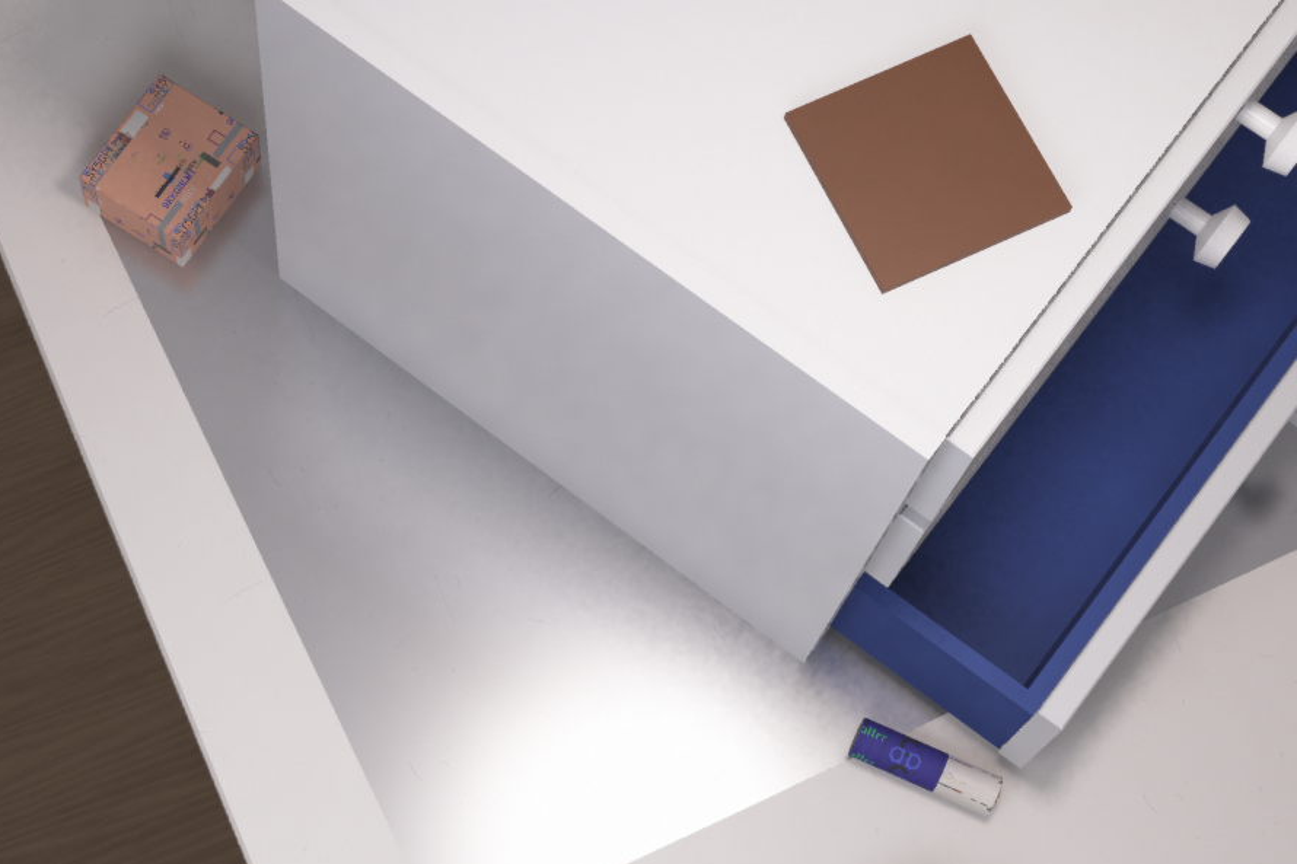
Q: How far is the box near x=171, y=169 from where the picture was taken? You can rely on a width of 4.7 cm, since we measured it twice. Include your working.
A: Real size ~ 4.7 cm (your figure)
Opposite edges: (117, 128), (225, 210)
Size in the image = sqrt((225 - 117)**2 + (210 - 128)**2) = 136 px
Focal length ~ 2650 px
Depth = focal length * real size / size in the image = 2650 * 4.7 / 136 = 91.6 cm
